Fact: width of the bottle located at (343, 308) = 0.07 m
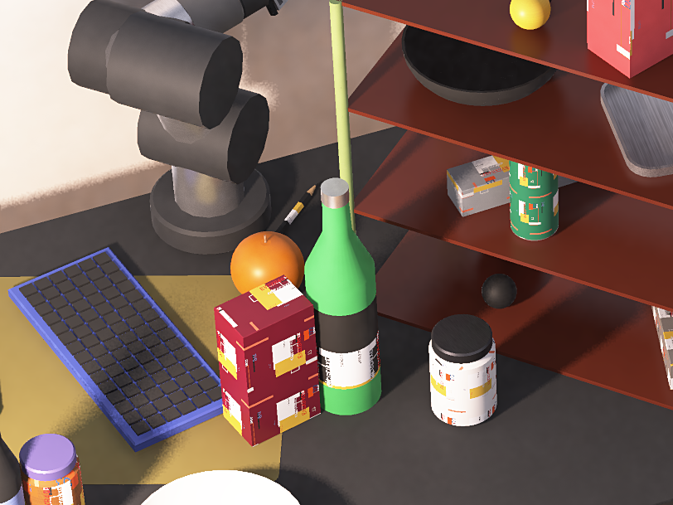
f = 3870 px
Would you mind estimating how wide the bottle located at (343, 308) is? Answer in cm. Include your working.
True size = 7.0 cm (given)
Answer: 7.0 cm
